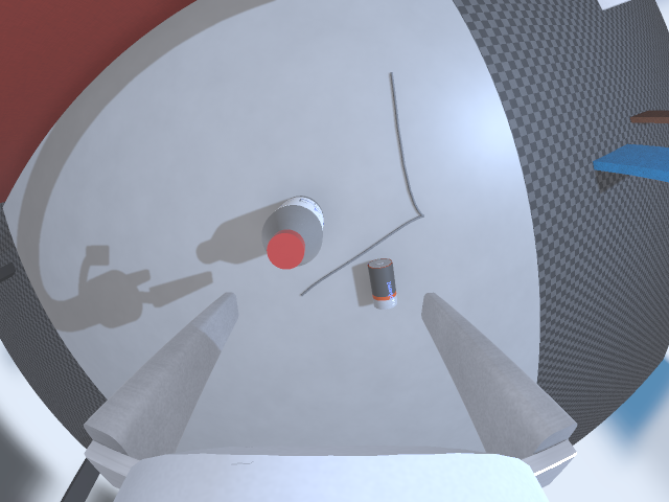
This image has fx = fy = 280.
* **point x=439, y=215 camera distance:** 0.35 meters
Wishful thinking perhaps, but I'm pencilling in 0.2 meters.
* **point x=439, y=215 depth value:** 0.35 meters
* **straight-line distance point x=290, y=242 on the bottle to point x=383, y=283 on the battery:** 0.17 meters
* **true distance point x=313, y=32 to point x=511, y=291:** 0.49 meters
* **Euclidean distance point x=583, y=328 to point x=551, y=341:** 0.41 meters
